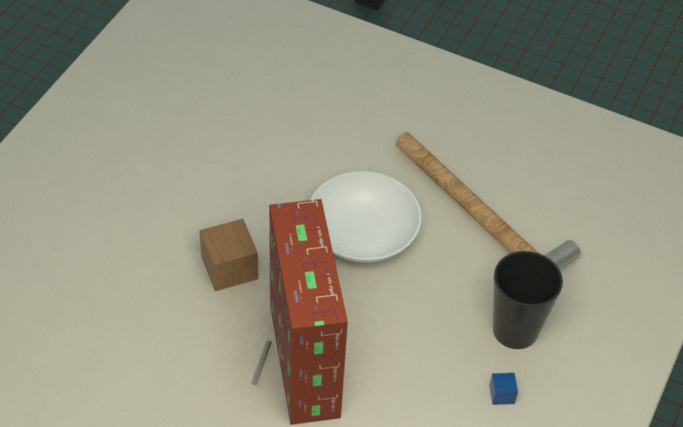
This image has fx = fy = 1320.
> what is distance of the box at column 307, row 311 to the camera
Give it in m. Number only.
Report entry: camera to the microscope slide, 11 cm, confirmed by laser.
1.4
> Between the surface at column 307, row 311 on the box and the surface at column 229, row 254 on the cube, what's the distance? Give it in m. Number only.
0.25
